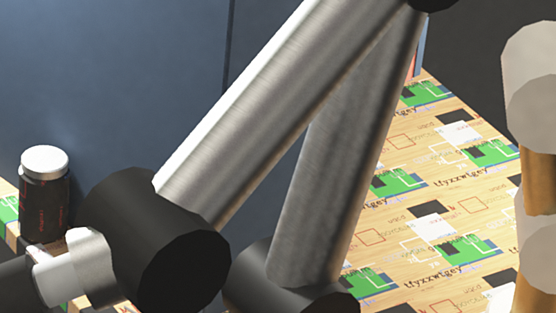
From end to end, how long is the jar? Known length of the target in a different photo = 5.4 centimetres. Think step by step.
Depth ≈ 275.4 cm
Edges: (42, 242), (44, 145)
Size in the image = √((44 - 42)² + (242 - 145)²) = 97 px
Focal length ≈ 2240 px
Real size = depth · size in the image / focal length = 275.4 · 97 / 2240 = 11.9 cm
